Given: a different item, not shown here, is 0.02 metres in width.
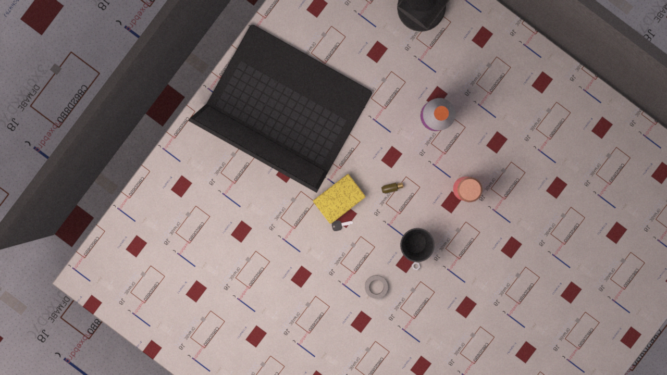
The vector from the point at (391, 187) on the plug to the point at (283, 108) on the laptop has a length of 0.3 metres.
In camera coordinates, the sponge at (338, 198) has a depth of 3.6 metres.
